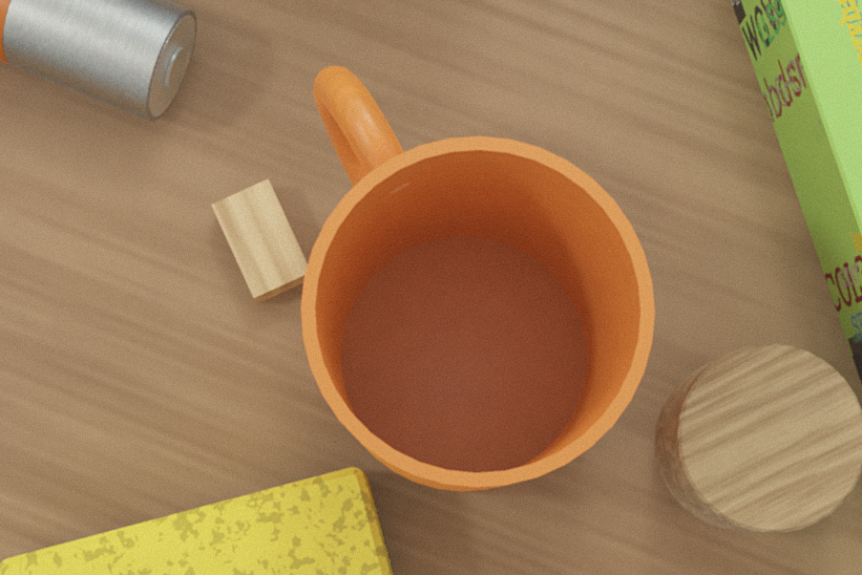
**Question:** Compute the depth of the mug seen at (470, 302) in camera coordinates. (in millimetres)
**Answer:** 407 mm.

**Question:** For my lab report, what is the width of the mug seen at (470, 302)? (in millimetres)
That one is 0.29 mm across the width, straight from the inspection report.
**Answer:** It looks closer to 74 mm, so I'd double-check that 0.29 mm.

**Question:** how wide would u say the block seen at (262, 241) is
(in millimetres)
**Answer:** 17 mm.

